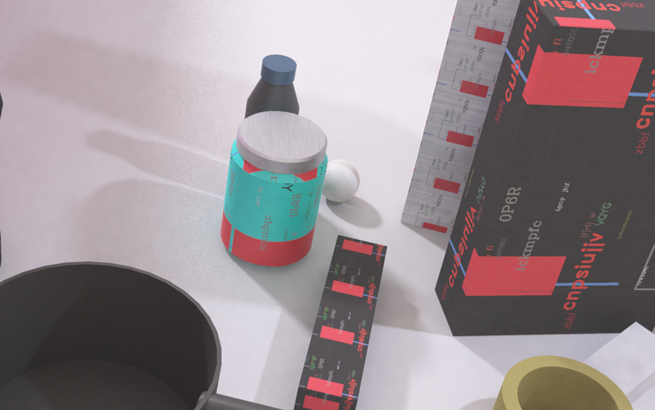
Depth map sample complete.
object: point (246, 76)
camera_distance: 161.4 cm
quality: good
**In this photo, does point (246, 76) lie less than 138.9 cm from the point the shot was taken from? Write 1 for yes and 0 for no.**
0

